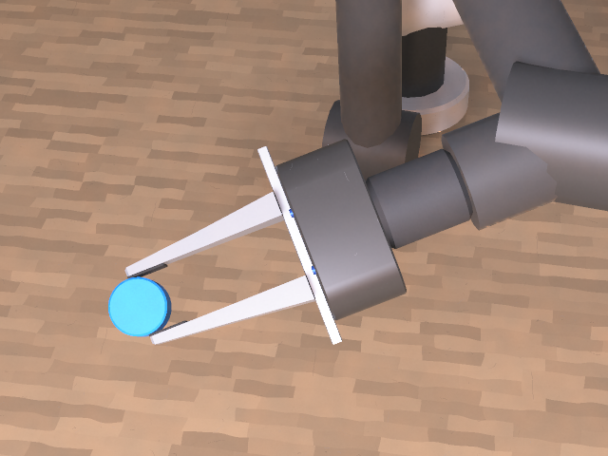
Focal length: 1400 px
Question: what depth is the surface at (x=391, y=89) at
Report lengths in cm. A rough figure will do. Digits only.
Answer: 127

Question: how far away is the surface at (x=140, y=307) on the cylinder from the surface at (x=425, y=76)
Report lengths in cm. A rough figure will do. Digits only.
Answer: 80

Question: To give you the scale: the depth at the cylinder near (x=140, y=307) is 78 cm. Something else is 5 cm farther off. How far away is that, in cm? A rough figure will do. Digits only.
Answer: 83

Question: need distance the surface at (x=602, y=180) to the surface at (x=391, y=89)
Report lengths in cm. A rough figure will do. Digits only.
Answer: 53

